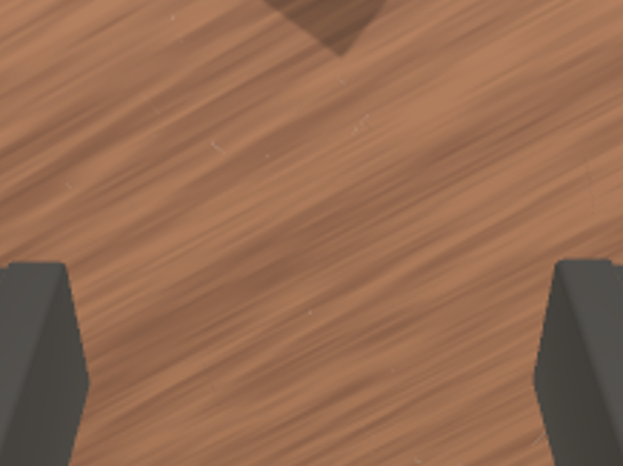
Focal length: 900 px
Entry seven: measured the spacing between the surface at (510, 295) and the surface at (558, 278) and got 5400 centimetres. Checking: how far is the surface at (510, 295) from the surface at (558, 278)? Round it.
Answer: I think there's been a mix-up: it looks like 21 centimetres, not 5400 centimetres.
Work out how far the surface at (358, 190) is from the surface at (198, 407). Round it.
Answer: That's roughly 10 centimetres.
